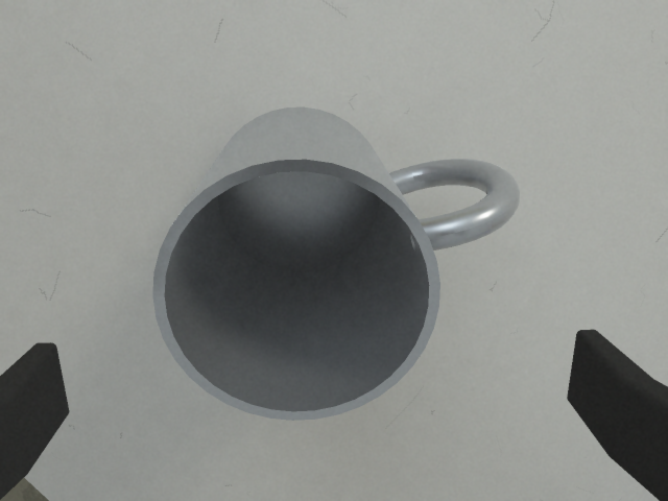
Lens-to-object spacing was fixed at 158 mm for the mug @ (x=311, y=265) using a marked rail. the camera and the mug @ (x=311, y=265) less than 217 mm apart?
yes

